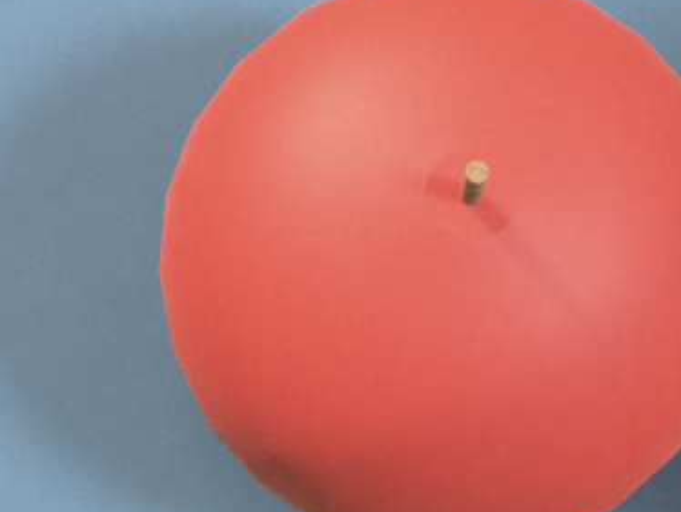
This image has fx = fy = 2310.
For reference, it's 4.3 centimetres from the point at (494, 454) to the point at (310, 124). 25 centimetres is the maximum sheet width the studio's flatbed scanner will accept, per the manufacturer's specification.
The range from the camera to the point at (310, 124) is 26.4 centimetres.
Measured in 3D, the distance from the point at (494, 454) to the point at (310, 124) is 4.3 centimetres.
